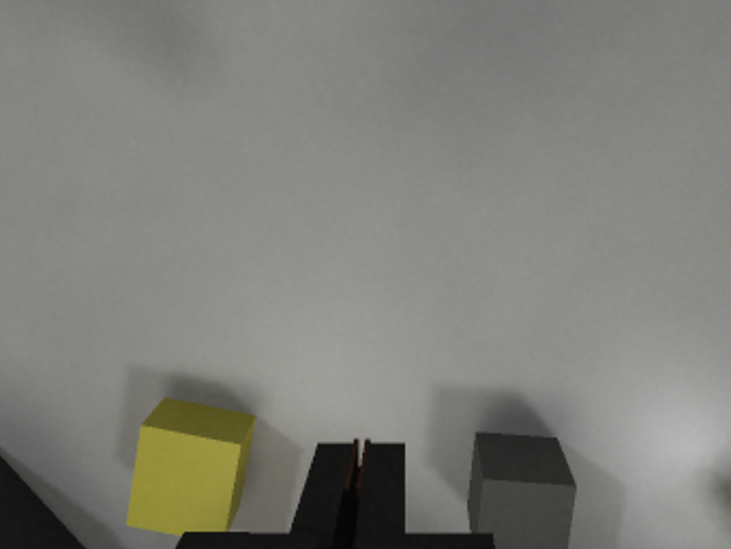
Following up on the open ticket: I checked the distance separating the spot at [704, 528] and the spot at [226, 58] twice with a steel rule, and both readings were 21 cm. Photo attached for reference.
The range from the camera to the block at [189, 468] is 20 cm.
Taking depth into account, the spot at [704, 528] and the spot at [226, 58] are 21 cm apart.
